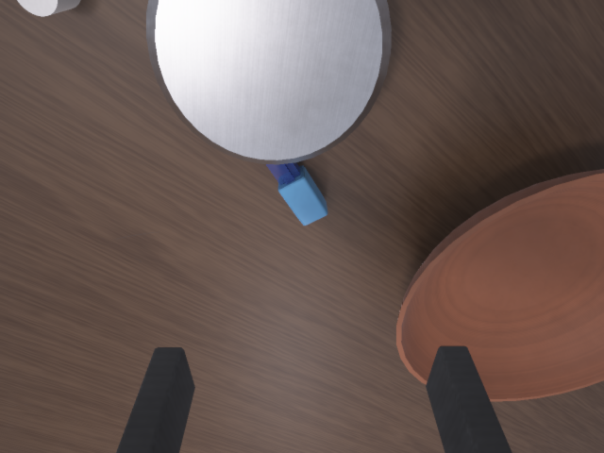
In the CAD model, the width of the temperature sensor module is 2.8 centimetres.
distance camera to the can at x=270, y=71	13.3 centimetres.
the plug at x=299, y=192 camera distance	18.7 centimetres.
